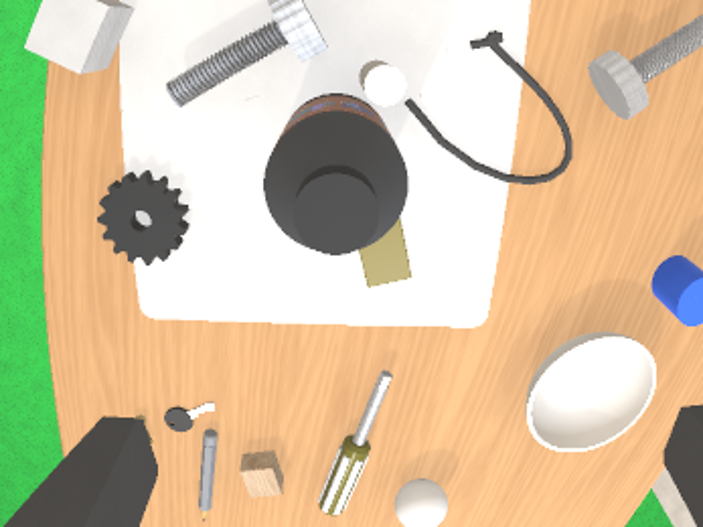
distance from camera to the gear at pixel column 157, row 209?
It's 30.2 cm away.
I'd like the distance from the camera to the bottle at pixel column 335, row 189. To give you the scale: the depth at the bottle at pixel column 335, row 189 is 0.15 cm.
About 18.6 cm, going by the photo. Is 0.15 cm a typo?
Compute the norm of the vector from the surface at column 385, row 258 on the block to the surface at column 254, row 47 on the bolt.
Straight line: 13.6 cm.
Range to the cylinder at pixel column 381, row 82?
Its depth is about 23.7 cm.
